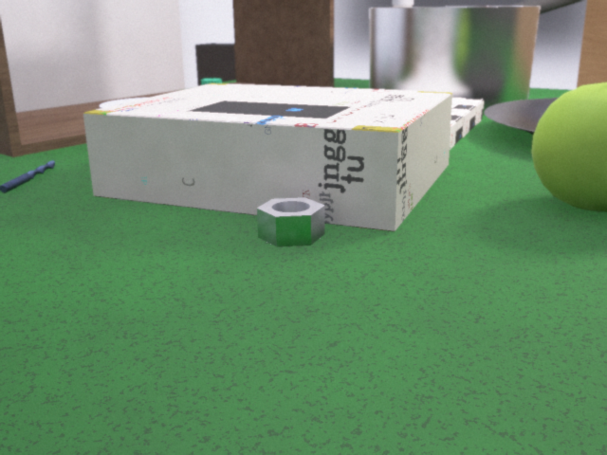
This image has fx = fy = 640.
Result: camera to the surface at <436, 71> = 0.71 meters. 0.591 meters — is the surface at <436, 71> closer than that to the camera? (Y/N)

N

